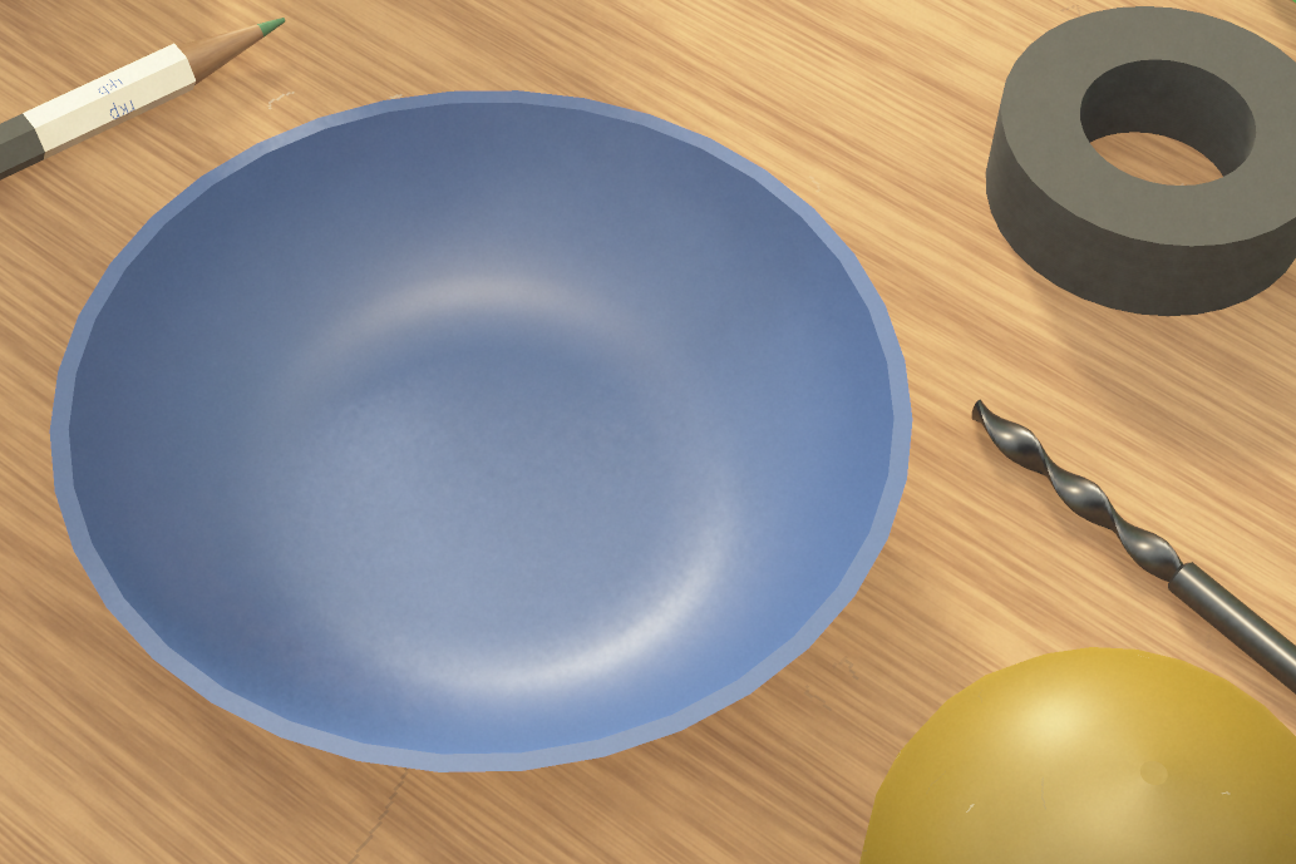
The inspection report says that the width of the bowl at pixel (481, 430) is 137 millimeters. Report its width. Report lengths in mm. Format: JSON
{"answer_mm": 137}
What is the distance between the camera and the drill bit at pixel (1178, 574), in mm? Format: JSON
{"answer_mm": 375}
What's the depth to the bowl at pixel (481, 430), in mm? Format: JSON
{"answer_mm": 392}
